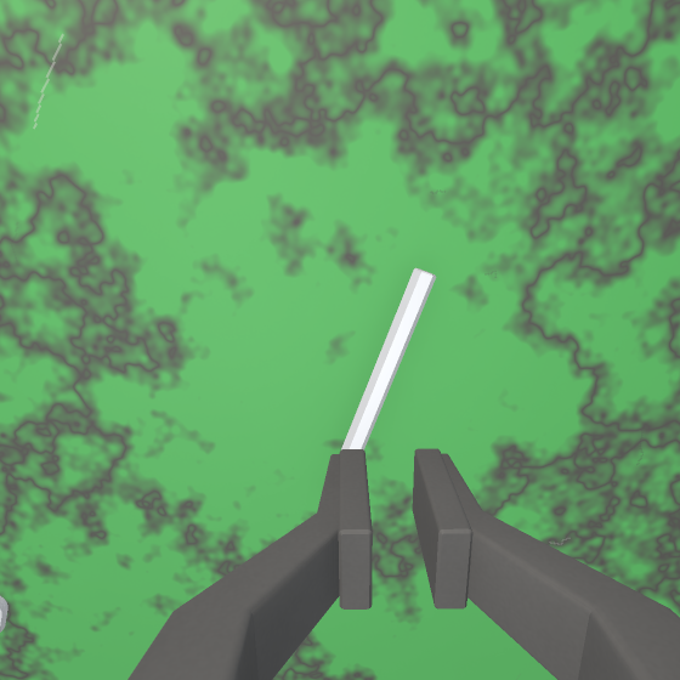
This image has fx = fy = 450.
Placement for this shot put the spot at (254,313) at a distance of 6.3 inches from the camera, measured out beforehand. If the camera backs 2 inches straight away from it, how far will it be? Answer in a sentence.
Going by the figure you gave, it's 8.3 inches.
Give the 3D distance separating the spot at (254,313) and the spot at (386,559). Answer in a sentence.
A straight line from the spot at (254,313) to the spot at (386,559) would be 4.6 inches long.
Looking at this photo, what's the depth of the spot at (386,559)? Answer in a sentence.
The range from the camera to the spot at (386,559) is 7.3 inches.
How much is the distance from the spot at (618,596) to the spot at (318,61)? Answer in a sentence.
The direct distance between the spot at (618,596) and the spot at (318,61) works out to 6 inches.
